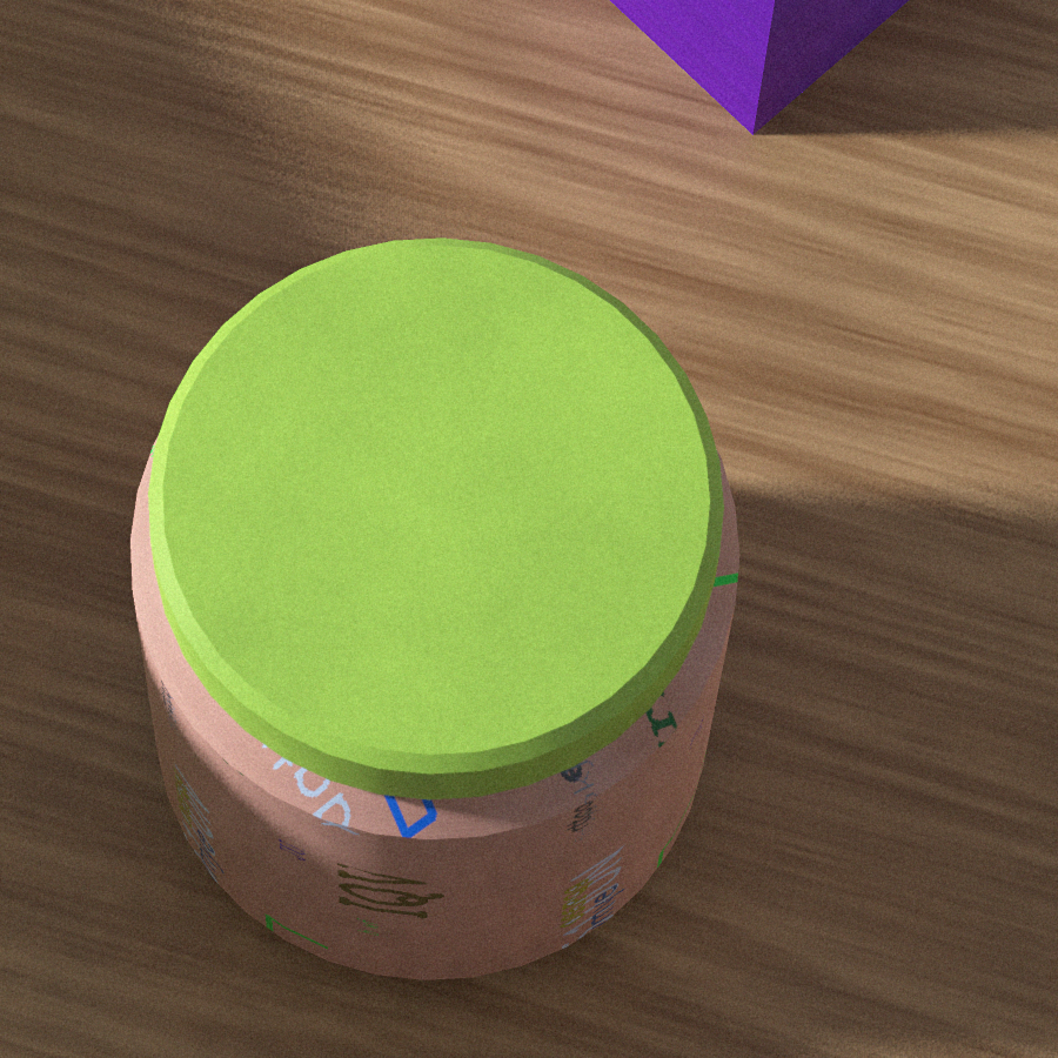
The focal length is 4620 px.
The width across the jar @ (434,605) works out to 82 millimeters.
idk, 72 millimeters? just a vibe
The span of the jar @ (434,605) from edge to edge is 82 millimeters.
